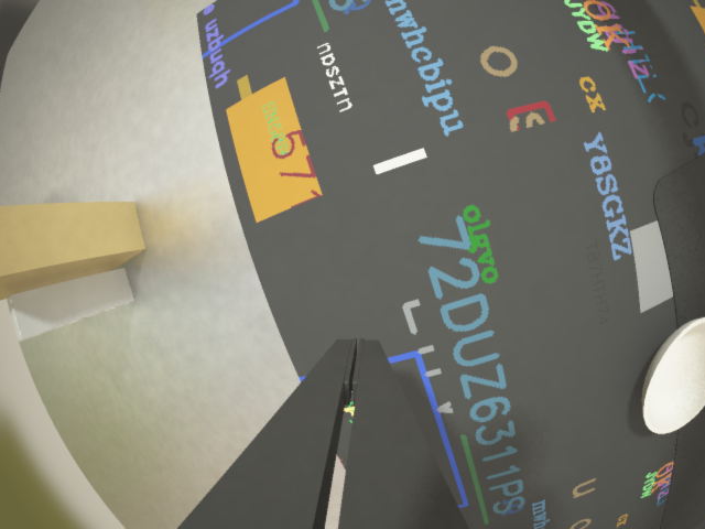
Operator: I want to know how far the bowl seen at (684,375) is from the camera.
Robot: about 11.6 centimetres
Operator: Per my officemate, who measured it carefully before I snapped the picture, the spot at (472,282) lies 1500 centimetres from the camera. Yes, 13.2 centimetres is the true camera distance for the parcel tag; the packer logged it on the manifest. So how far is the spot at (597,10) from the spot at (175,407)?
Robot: about 181 centimetres
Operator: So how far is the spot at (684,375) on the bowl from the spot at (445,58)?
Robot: about 25.6 centimetres
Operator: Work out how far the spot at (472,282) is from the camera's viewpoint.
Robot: I think there's been a mix-up: it looks like 15 centimetres, not 1500 centimetres.
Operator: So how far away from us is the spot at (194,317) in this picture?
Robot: about 116.4 centimetres
